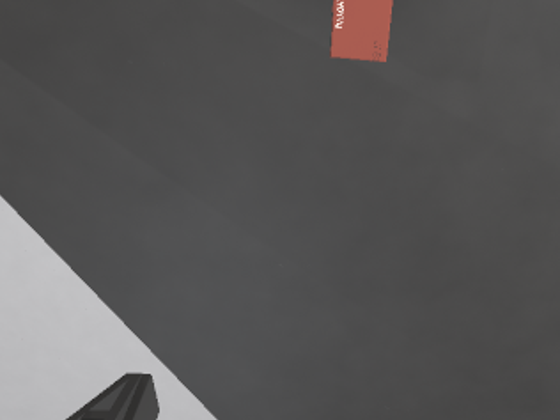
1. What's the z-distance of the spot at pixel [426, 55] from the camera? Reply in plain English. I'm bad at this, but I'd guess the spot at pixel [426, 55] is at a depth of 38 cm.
The camera sees the spot at pixel [426, 55] at a depth of 42.3 cm.
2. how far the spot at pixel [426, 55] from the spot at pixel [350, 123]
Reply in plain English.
Between the spot at pixel [426, 55] and the spot at pixel [350, 123], the distance is 6.7 cm.
